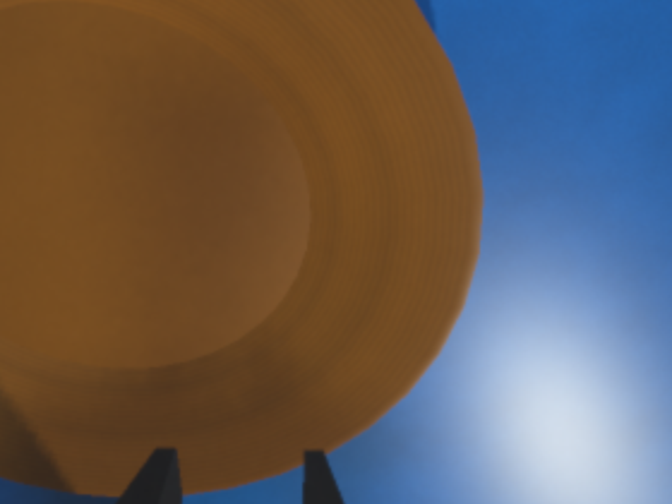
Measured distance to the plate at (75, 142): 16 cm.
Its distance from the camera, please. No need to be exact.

16 cm

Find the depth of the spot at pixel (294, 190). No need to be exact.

around 17 cm

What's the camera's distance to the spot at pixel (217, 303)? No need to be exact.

around 19 cm

